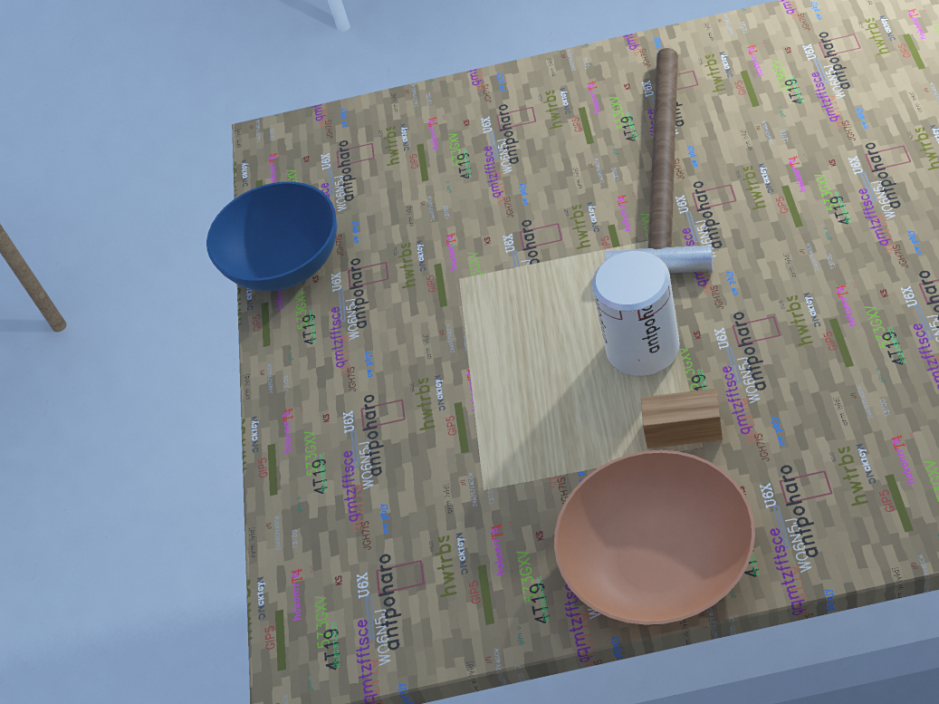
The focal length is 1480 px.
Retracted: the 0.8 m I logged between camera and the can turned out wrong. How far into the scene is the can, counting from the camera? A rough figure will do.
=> Approx. 1.4 m.
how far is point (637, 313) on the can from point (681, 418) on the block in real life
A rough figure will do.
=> Approx. 0.1 m.
